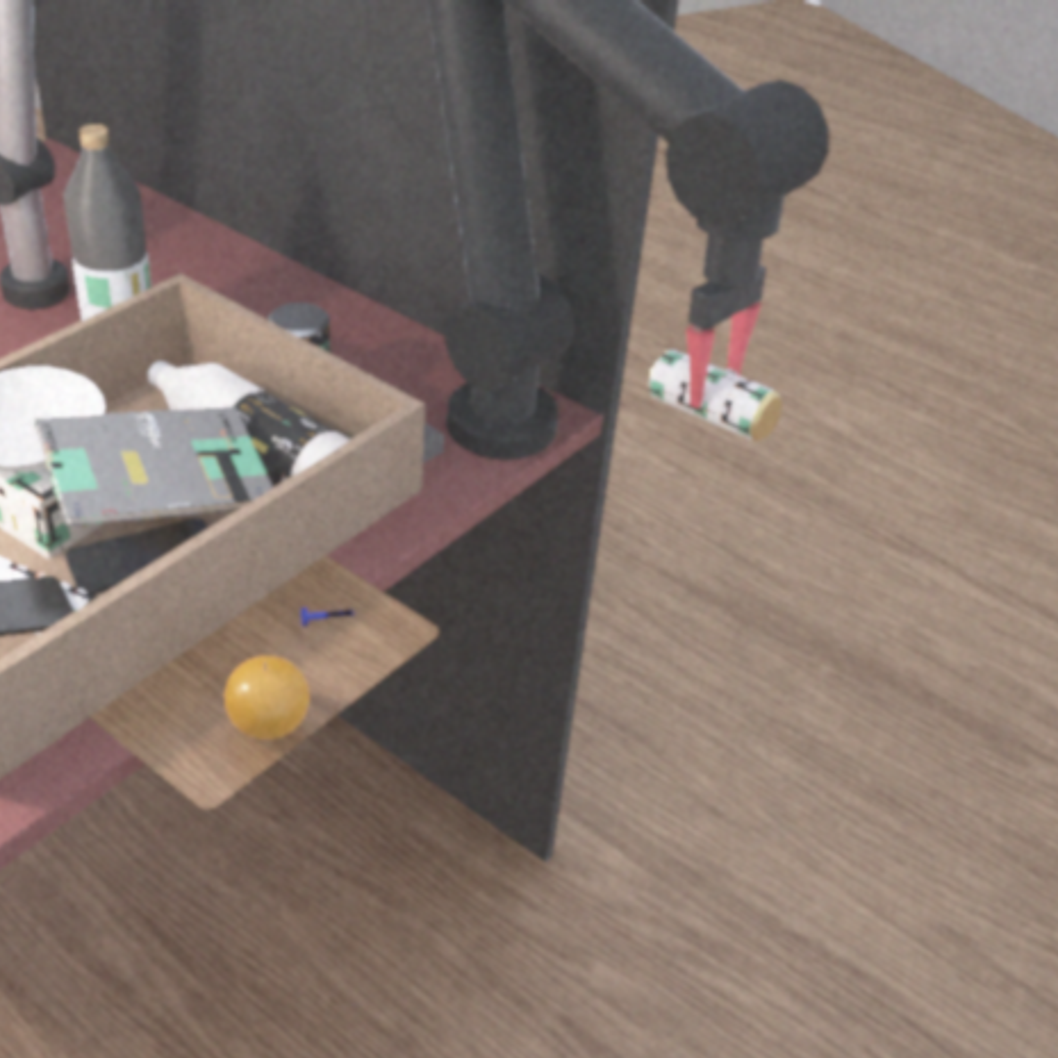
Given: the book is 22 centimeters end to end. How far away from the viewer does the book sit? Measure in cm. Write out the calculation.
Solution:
Actual span = 22.0 cm (given)
Opposite edges: (50, 472), (256, 453)
Span in pixels = sqrt((256 - 50)^2 + (472 - 453)^2) = 207 px
Focal length: about 1390 px
Depth = focal length * actual span / span in pixels = 1390 * 22.0 / 207 = 147.7 cm
